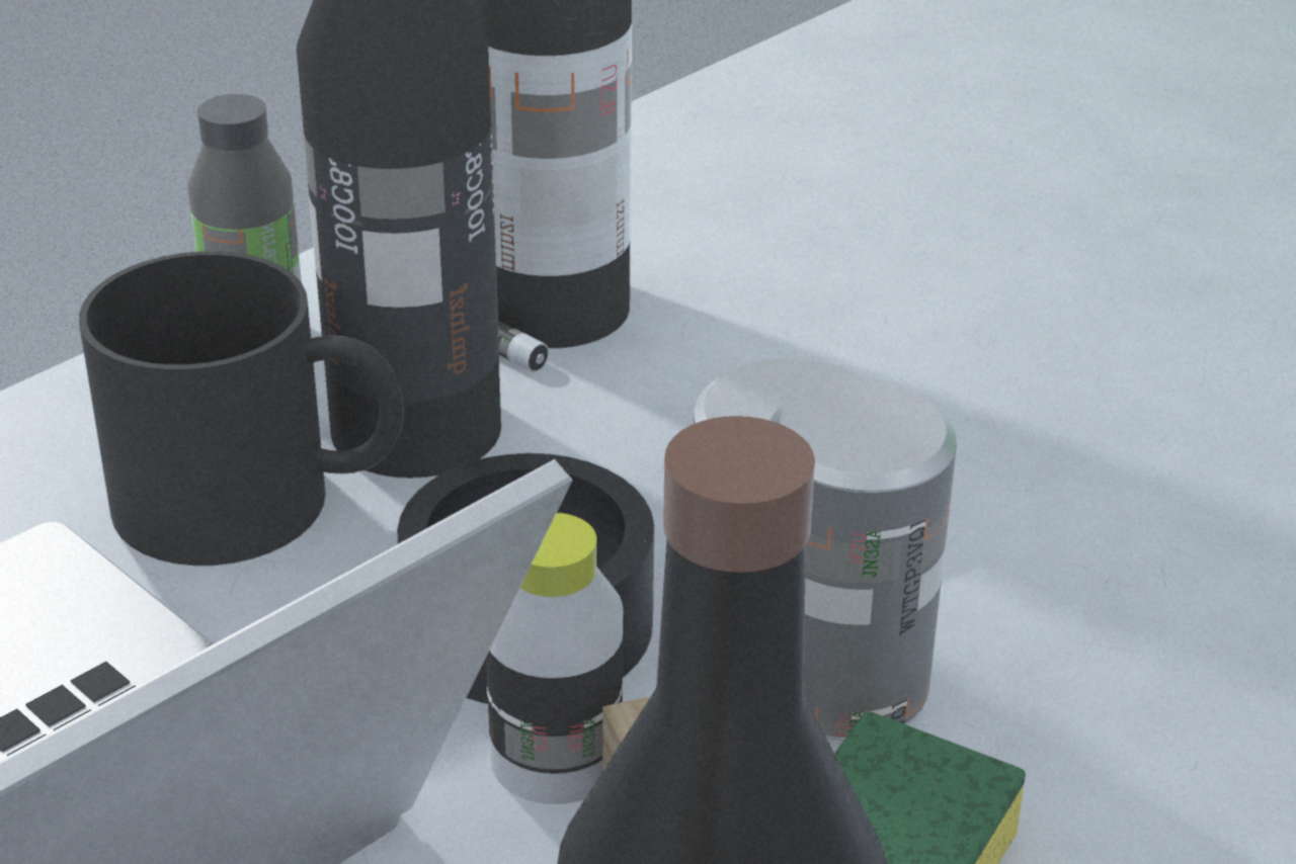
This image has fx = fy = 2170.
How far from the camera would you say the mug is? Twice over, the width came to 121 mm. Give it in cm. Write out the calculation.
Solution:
Real span = 12.1 cm (your figure)
Opposite edges: (95, 426), (395, 377)
Apparent span = sqrt((395 - 95)^2 + (426 - 377)^2) = 304 px
Depth = focal length * real span / apparent span = 2170 * 12.1 / 304 = 86.4 cm
